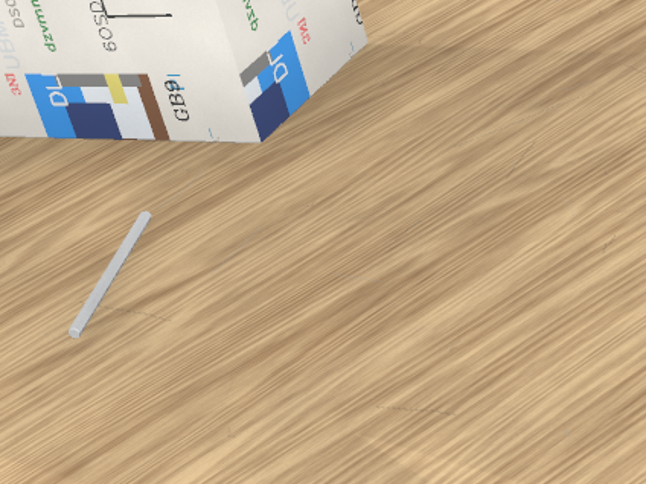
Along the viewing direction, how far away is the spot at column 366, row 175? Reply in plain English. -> Looks like 0.609 meters.
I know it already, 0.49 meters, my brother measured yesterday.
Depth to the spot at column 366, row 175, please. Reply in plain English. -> It's 0.49 meters, as stated.
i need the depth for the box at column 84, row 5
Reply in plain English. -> It's 0.528 meters away.
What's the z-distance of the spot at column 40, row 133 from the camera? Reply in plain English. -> The camera is 0.565 meters from the spot at column 40, row 133.
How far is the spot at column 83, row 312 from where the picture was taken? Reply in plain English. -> The depth is 0.462 meters.
